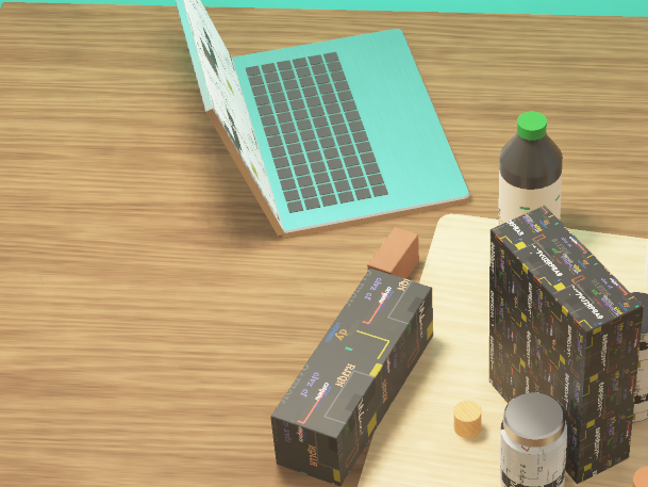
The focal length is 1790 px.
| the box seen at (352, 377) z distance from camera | 5.5 ft. |
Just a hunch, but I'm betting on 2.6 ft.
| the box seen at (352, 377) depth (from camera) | 5.5 ft. |
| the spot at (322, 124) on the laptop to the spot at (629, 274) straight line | 1.3 ft. |
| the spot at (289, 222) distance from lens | 6.4 ft. |
